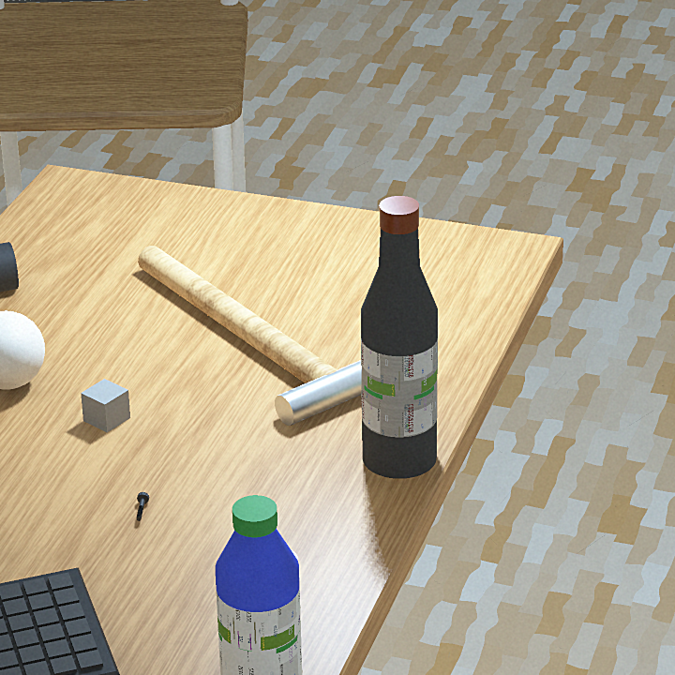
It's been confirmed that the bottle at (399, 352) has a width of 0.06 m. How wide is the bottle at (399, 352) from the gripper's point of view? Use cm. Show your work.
Physical span ≈ 6.0 cm, as given
So the width is 6.0 cm.
